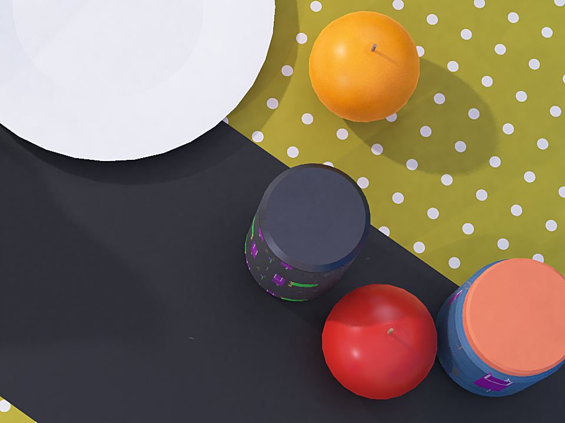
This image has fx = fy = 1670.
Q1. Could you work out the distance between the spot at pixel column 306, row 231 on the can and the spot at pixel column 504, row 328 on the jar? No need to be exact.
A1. 15 cm

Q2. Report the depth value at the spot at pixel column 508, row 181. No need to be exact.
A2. 123 cm

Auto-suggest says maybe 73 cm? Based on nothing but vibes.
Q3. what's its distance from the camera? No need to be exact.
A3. 123 cm

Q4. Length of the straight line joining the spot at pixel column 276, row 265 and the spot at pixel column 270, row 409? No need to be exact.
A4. 12 cm

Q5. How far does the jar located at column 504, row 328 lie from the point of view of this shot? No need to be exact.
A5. 110 cm

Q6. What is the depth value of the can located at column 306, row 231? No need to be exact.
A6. 109 cm

